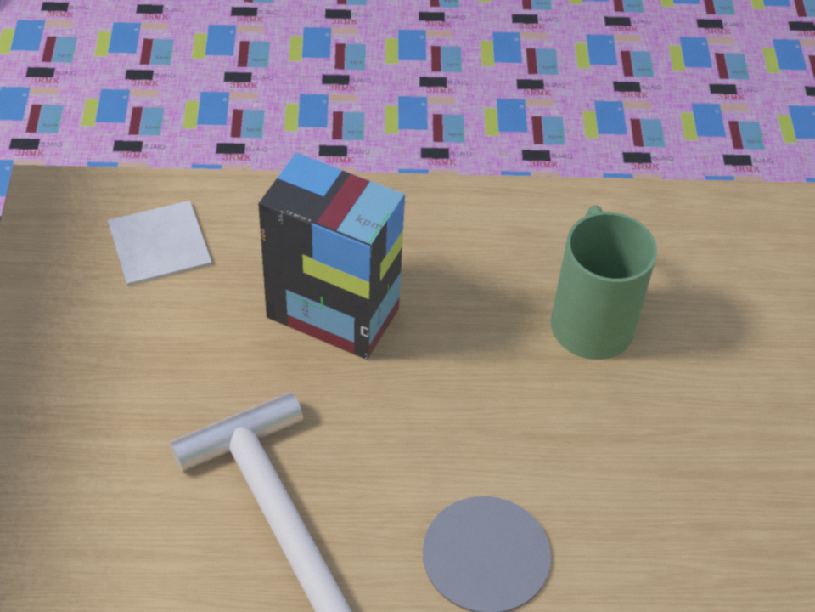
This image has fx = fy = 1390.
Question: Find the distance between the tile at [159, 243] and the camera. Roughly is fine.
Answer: Around 130 centimetres

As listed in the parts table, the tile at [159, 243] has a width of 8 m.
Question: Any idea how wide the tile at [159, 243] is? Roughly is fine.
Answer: I think there's been a mix-up: it looks like 8 centimetres, not 8 m.

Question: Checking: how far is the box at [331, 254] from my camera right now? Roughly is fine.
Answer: Around 114 centimetres

